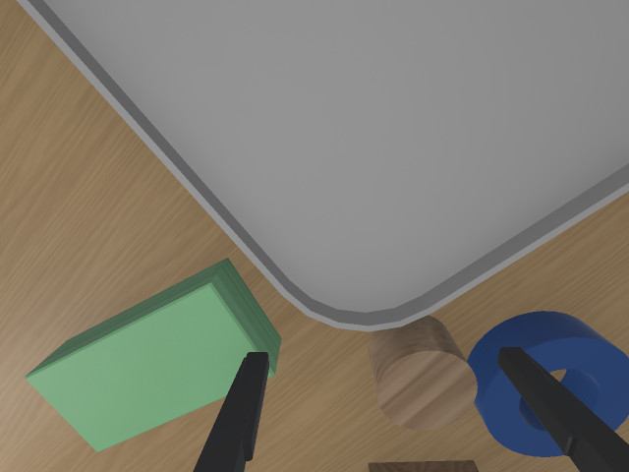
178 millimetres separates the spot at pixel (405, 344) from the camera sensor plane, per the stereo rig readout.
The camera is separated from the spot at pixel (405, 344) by 178 millimetres.
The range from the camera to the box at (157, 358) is 175 millimetres.
